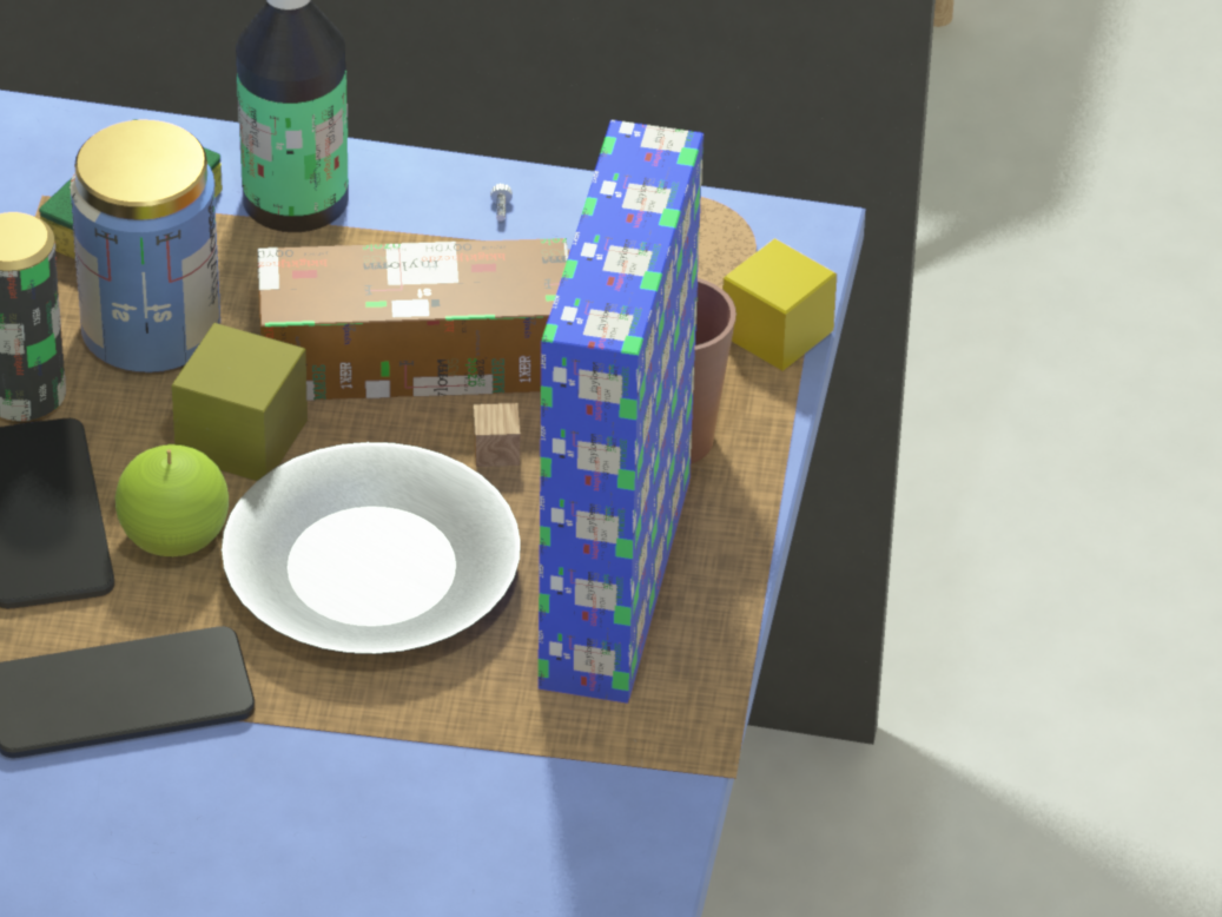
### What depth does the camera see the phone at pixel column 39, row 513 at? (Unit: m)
Approximately 3.06 m

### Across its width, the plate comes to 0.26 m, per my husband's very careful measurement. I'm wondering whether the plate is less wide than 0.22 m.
No

